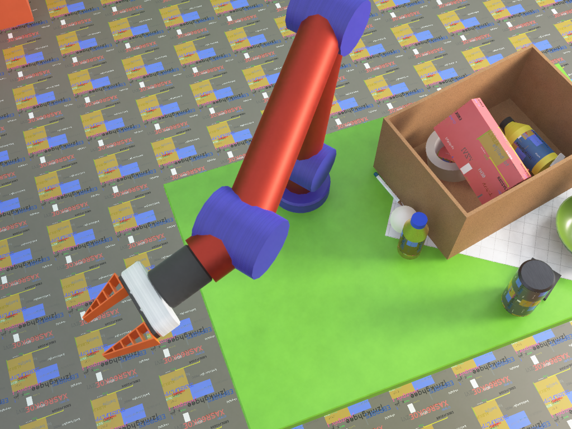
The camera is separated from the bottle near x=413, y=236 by 1.4 metres.
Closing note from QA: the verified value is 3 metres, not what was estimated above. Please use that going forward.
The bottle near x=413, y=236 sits 3 metres from the camera.
